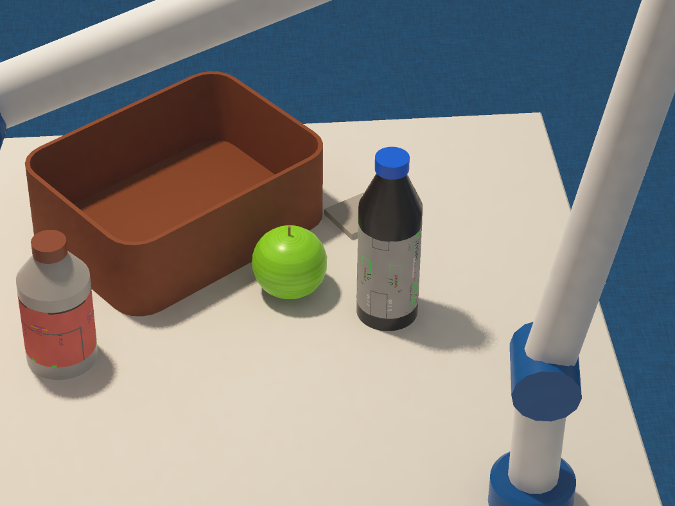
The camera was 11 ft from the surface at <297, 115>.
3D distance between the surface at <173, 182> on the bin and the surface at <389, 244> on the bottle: 1.1 ft
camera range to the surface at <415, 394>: 5.4 ft
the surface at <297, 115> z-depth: 11 ft
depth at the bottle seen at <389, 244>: 5.4 ft
